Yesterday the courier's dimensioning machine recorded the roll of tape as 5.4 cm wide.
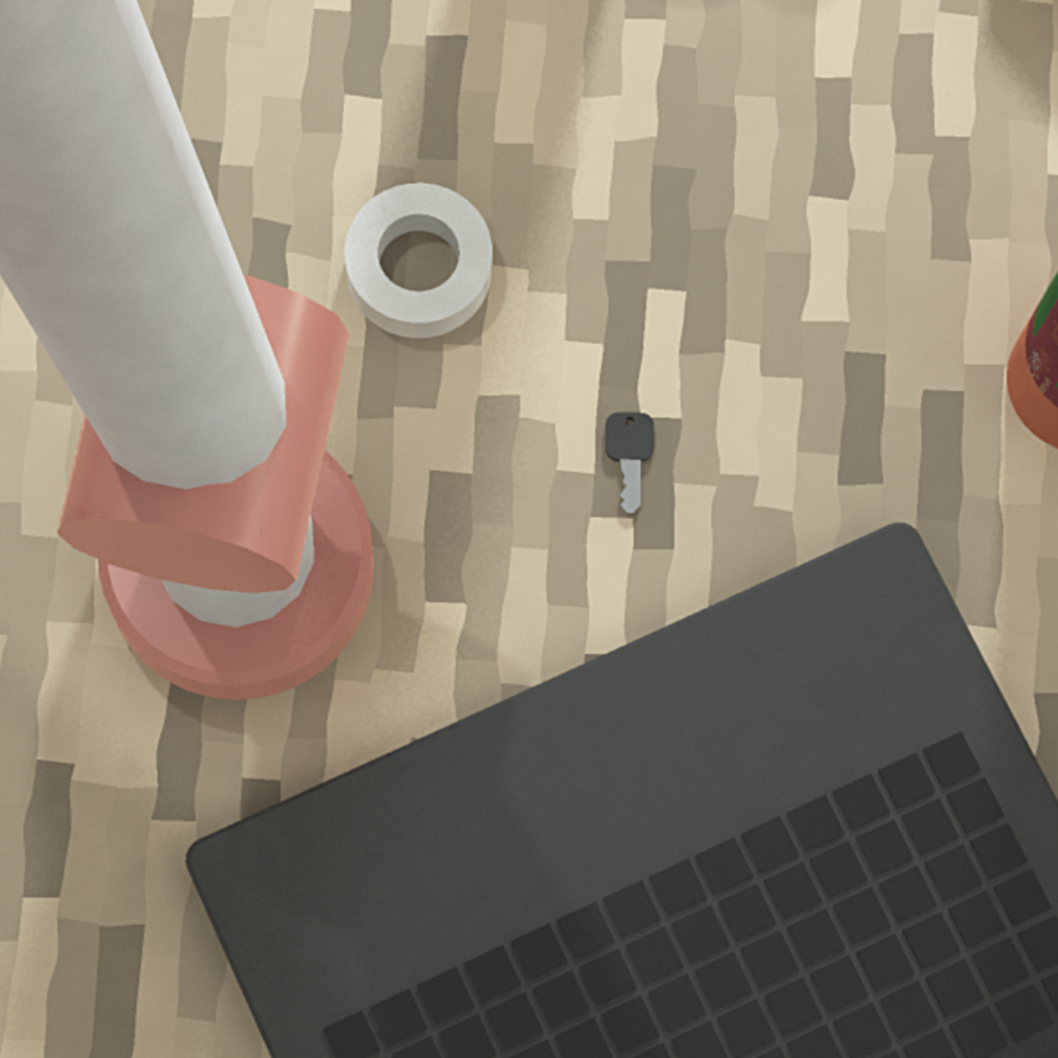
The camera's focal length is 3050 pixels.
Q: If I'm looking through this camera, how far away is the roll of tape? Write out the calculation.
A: Actual size = 5.4 cm (from the question)
Edge pixels: (346, 260), (491, 260)
Apparent size = 491 - 346 = 145 px
Distance from the camera = focal length * actual size / apparent size = 3050 * 5.4 / 145 = 113.6 cm
